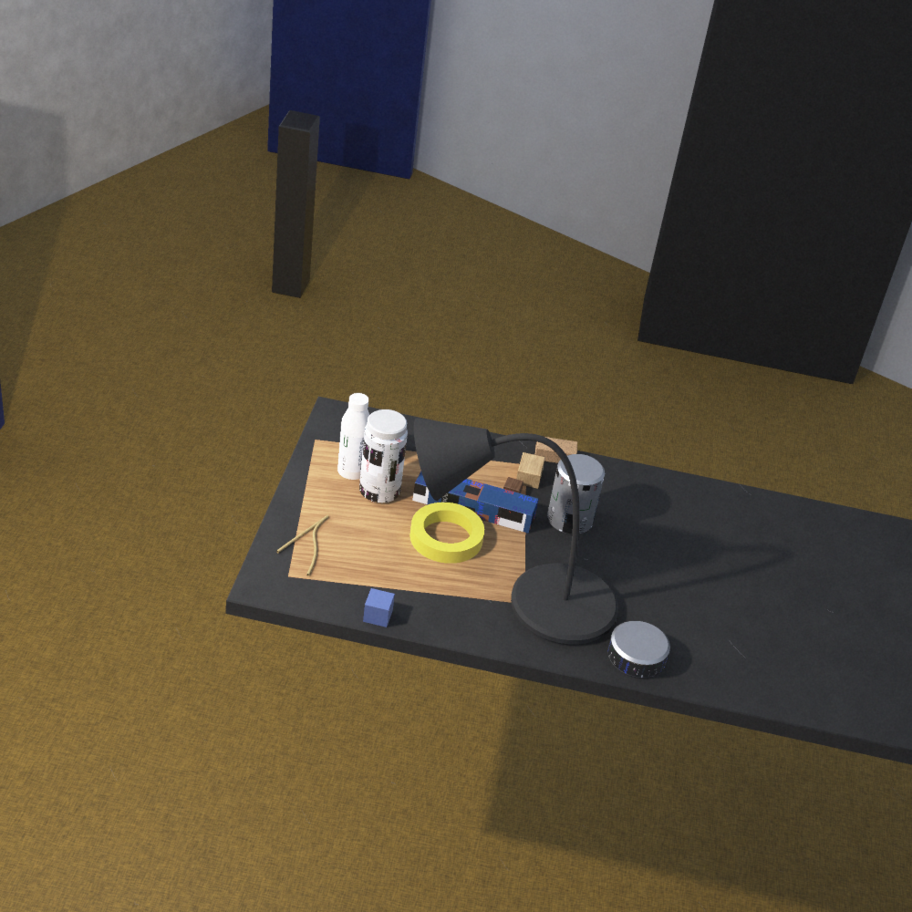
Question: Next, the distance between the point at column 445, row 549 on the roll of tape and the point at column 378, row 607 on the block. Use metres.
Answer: 0.17 m

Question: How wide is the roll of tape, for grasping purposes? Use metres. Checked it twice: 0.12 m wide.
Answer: 0.12 m

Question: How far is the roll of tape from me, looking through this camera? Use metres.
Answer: 2.3 m

